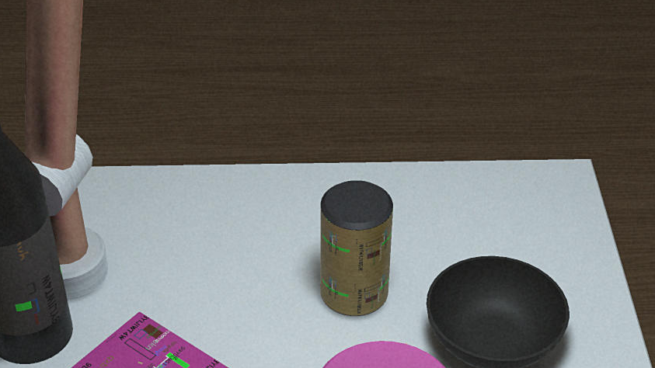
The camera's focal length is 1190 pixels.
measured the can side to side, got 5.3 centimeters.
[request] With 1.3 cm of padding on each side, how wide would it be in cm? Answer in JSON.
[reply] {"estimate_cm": 7.9}
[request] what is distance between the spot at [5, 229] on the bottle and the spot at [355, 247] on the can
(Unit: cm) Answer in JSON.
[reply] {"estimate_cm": 25.1}
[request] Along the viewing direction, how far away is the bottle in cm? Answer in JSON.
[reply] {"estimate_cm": 80.8}
